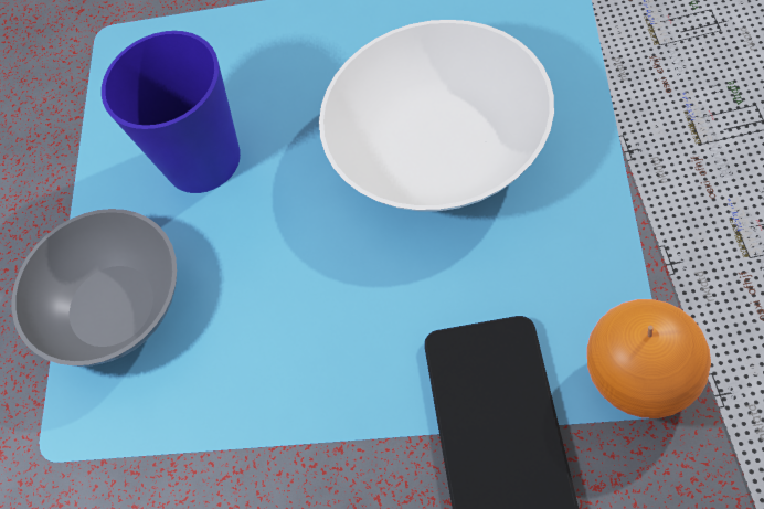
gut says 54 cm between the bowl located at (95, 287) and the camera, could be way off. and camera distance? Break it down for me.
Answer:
Physical size ≈ 11.0 cm
Endpoints: (13, 287), (174, 287)
Size in the image = 174 − 13 = 161 px
Focal length ≈ 1080 px
Depth = focal length × physical size ÷ size in the image = 1080 × 11.0 ÷ 161 = 73.8 cm
